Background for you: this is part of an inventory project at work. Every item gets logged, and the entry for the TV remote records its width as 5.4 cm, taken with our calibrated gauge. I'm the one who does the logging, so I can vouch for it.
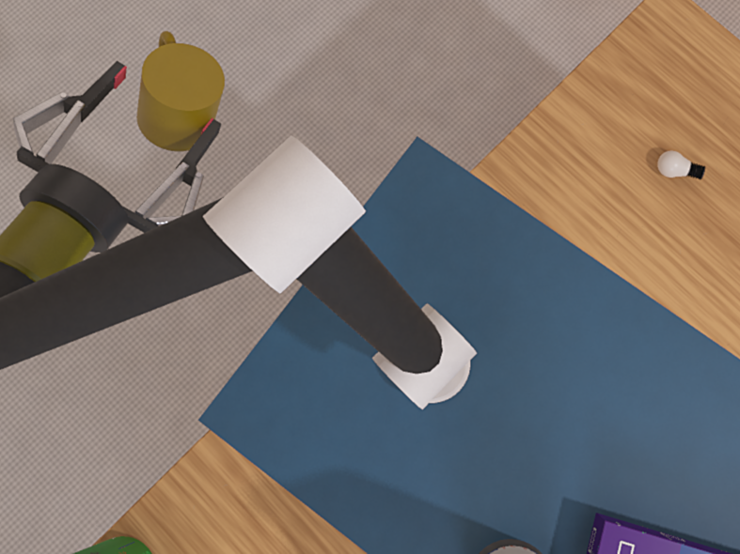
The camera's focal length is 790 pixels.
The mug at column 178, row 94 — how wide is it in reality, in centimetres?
7
